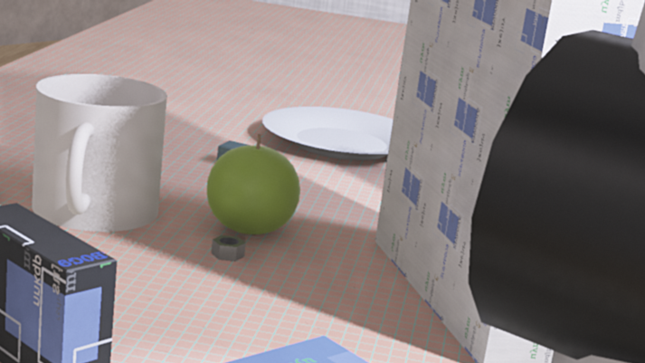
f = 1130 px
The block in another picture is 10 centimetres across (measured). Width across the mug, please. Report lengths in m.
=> 0.085
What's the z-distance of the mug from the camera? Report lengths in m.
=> 0.747
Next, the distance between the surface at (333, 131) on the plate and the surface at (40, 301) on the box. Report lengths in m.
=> 0.554
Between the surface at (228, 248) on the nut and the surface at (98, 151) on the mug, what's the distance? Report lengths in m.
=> 0.107
